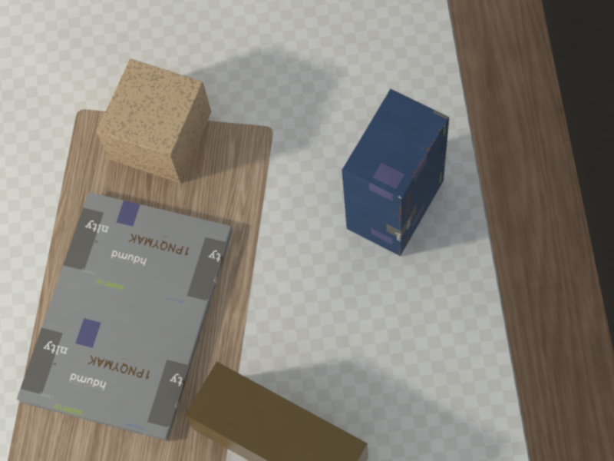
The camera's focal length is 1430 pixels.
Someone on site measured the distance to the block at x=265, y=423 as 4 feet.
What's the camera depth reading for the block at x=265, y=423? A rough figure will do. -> You said it's 4 feet.
